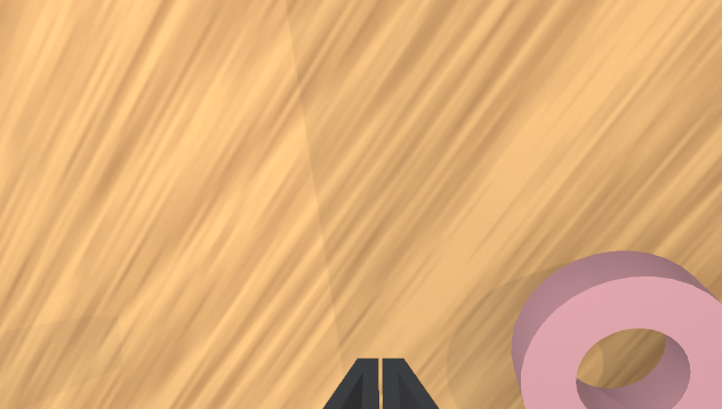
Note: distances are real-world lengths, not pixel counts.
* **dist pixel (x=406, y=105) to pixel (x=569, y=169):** 2 inches
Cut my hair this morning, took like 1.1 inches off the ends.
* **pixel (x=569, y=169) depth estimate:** 7.3 inches
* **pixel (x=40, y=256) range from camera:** 8.1 inches
